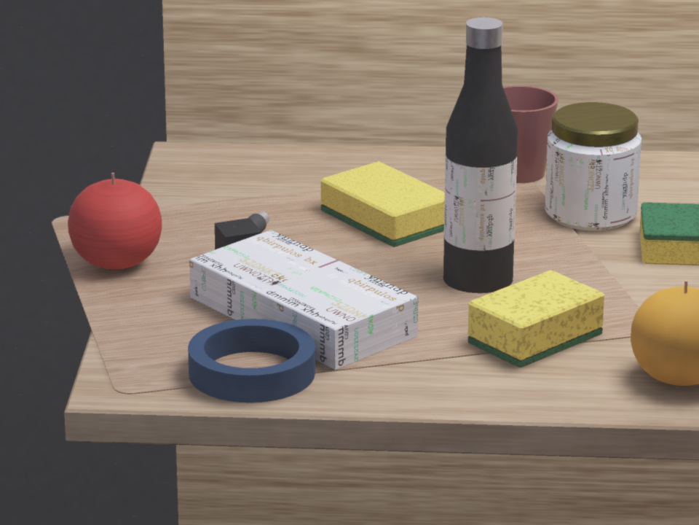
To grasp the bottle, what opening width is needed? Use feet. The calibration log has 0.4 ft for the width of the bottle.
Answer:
0.4 ft.
